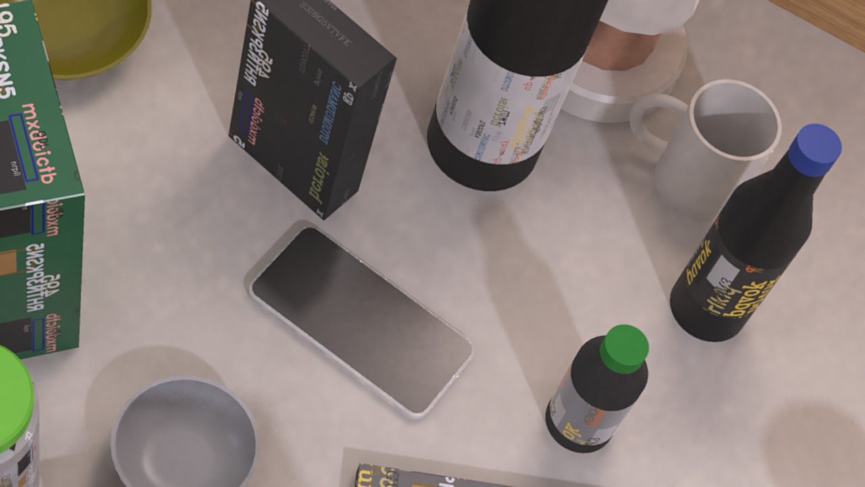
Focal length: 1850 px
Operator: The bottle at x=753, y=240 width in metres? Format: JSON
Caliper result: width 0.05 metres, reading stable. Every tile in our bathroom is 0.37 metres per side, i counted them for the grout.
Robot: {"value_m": 0.05}
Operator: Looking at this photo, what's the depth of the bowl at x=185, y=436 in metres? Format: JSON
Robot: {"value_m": 1.07}
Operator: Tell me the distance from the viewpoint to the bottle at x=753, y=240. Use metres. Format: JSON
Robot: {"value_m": 1.07}
